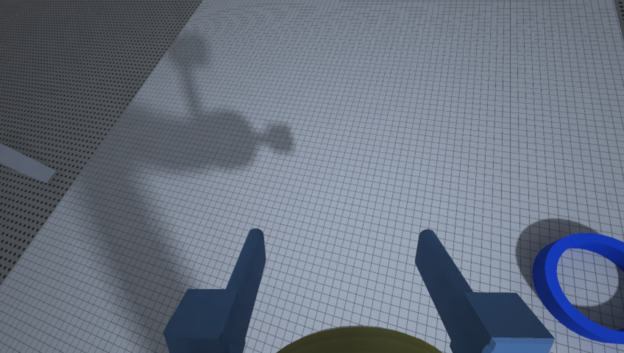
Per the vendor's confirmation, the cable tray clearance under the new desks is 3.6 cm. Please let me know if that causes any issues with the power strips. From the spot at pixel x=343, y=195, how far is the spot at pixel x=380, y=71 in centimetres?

22.4

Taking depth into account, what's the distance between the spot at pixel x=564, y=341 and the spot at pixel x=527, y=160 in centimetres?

19.4

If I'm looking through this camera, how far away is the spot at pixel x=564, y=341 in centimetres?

26

